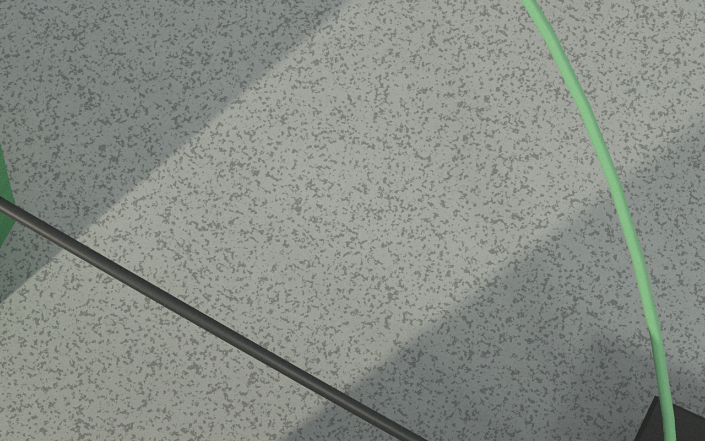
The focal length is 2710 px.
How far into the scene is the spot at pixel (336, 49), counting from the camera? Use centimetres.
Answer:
approximately 109.1 cm
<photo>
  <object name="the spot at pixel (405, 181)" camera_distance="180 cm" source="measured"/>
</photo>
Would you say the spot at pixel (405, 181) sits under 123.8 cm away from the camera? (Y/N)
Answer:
N
